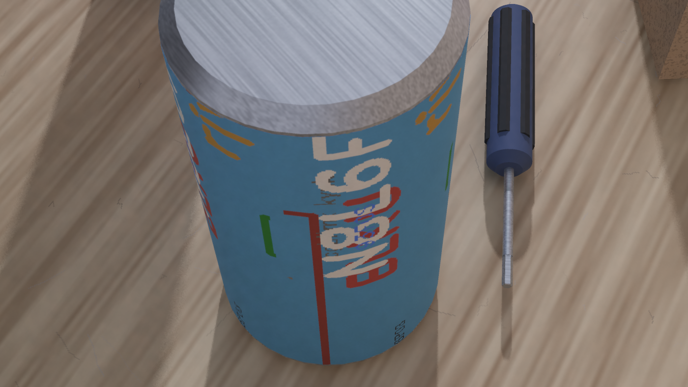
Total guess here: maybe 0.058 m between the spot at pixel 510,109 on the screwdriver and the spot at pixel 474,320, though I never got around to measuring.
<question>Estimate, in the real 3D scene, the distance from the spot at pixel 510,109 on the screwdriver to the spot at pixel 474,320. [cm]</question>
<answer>Around 7.1 cm.</answer>
